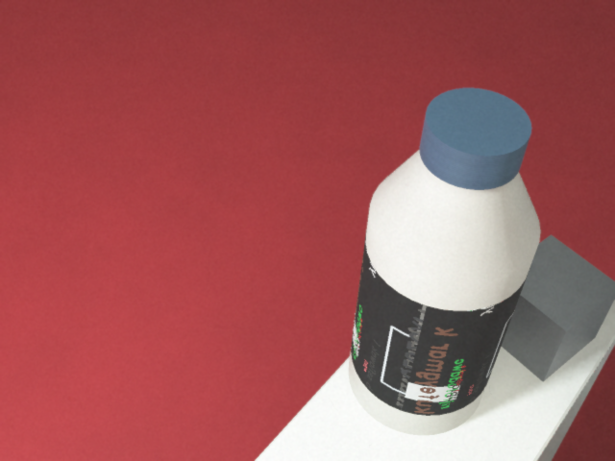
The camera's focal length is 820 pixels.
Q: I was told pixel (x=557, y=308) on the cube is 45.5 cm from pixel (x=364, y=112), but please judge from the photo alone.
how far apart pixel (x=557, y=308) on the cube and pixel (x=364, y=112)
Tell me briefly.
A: ~48.4 cm
